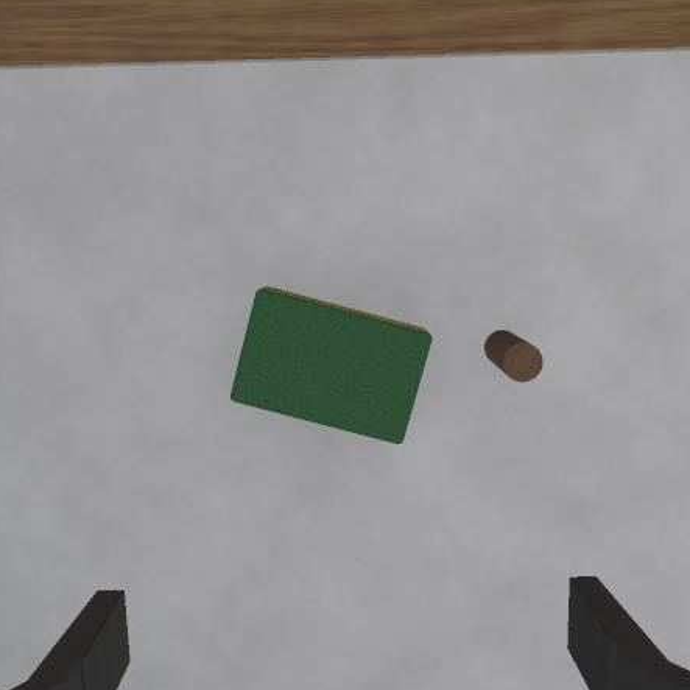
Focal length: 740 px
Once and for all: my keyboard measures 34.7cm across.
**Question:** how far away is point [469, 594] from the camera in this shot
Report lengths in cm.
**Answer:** 42.6cm from the camera.

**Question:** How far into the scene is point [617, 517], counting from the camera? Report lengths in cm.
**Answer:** The depth is 41.8cm.

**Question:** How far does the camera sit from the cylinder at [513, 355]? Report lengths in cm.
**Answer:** Estimated at 35.4cm.

